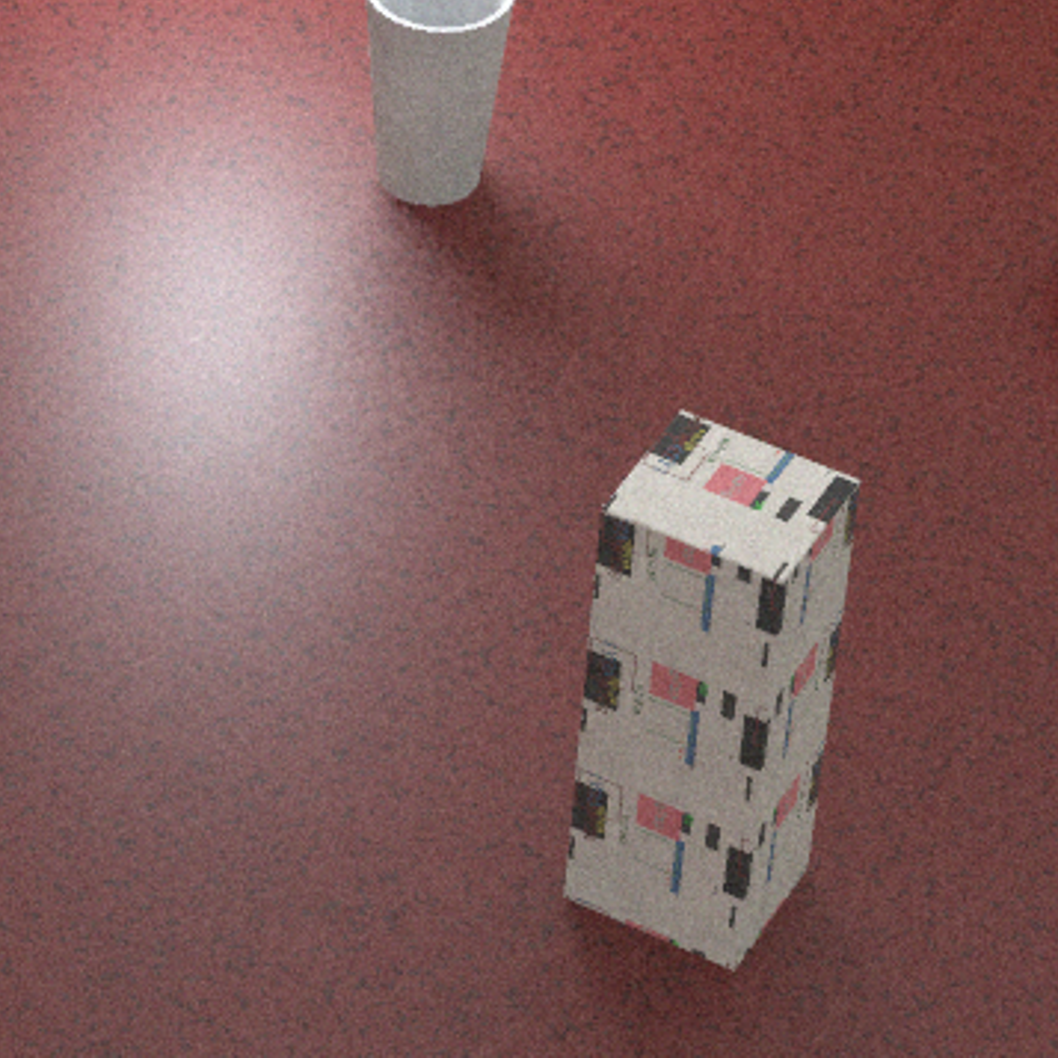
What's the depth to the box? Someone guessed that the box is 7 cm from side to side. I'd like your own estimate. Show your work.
Physical size ≈ 10.0 cm
Edge pixels: (588, 675), (828, 708)
Size in pixels = √((828 − 588)² + (708 − 675)²) = 242 px
Focal length ≈ 5400 px
Distance from the camera = focal length × physical size ÷ size in pixels = 5400 × 10.0 ÷ 242 = 223.1 cm
